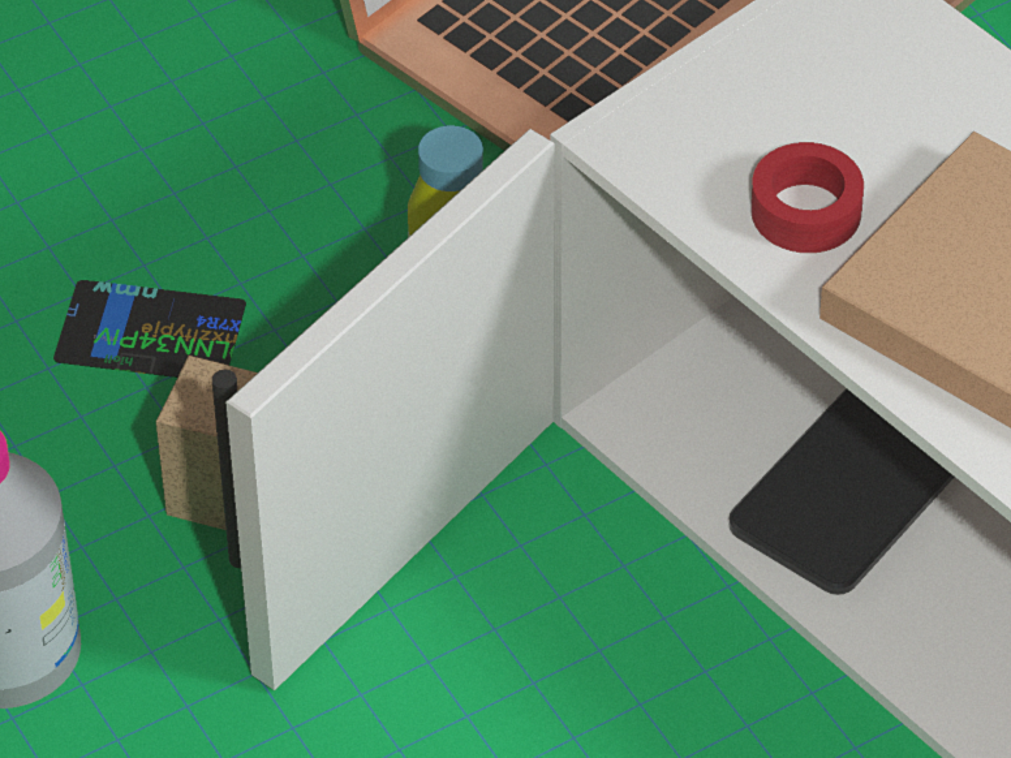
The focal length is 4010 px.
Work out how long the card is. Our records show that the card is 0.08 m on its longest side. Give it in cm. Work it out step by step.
True span ≈ 8.0 cm (given)
There's nothing to calculate: the length is 8.0 cm.
